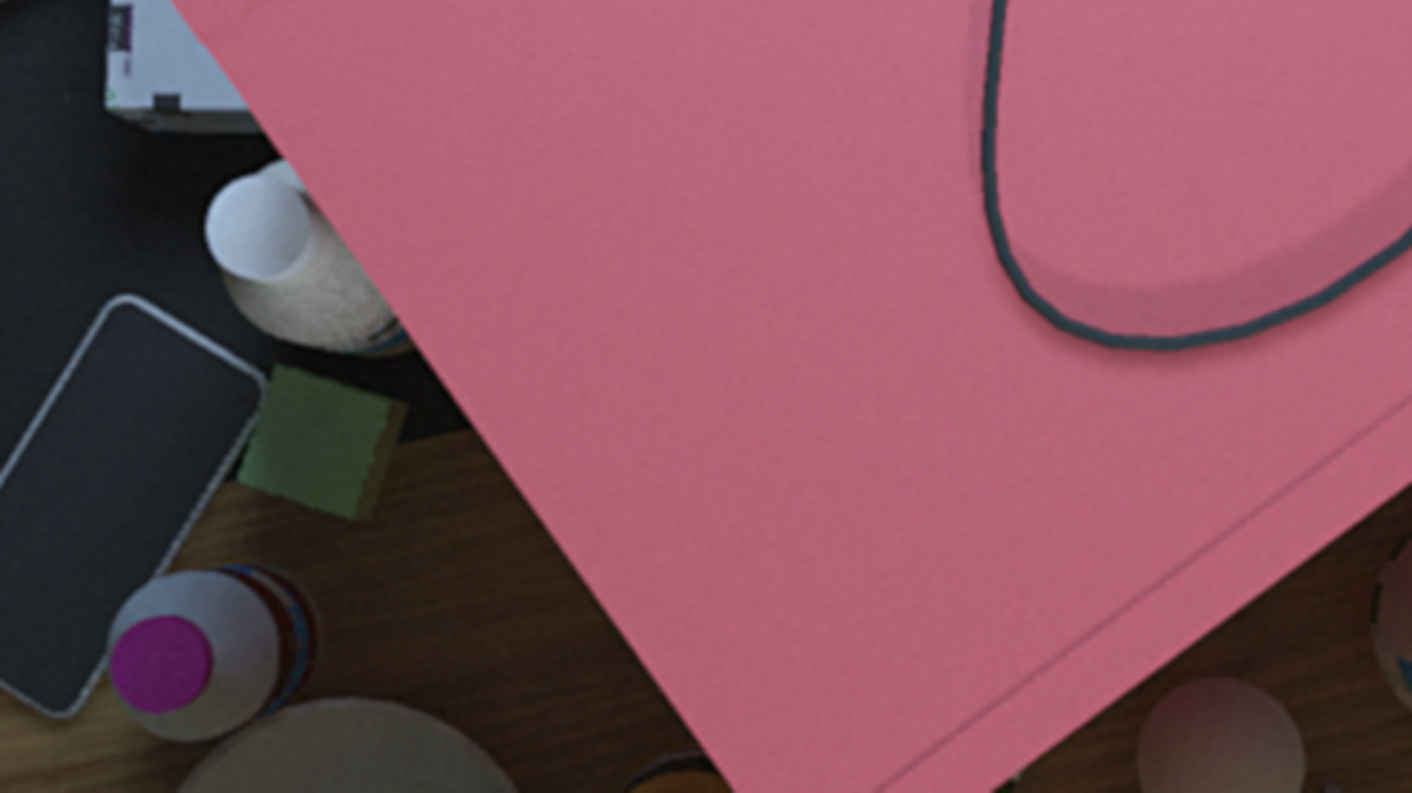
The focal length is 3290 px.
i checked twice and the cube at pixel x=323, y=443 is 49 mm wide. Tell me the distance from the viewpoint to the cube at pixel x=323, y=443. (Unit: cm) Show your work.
True size ≈ 4.9 cm (your figure)
Opposite edges: (257, 421), (388, 464)
Apparent size = sqrt((388 - 257)^2 + (464 - 421)^2) = 138 px
Distance from the camera = focal length * true size / apparent size = 3290 * 4.9 / 138 = 116.8 cm
